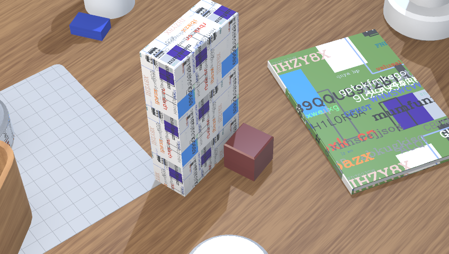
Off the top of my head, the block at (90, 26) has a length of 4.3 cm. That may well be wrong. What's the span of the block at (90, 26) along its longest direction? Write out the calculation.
Depth ≈ 95.3 cm
Endpoints: (71, 22), (108, 30)
Size in pixels = √((108 − 71)² + (30 − 22)²) = 38 px
Focal length ≈ 830 px
True size = depth × size in pixels ÷ focal length = 95.3 × 38 ÷ 830 = 4.4 cm
